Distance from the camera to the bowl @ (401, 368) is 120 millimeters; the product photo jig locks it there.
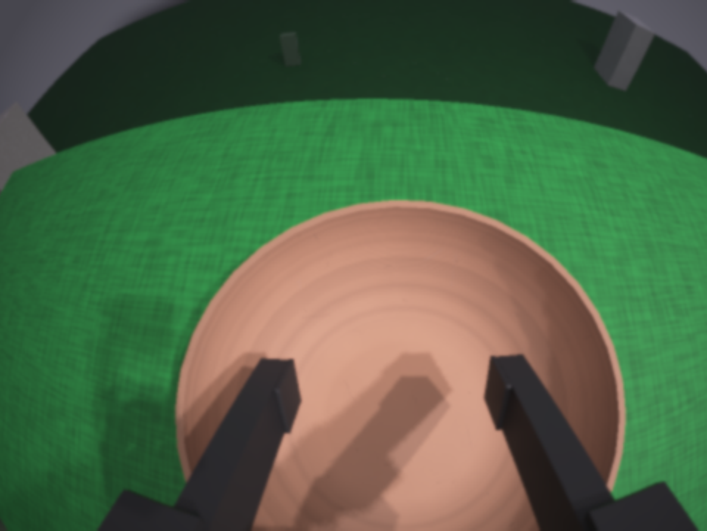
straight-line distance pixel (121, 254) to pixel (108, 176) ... 89 millimeters
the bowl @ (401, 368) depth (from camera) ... 120 millimeters
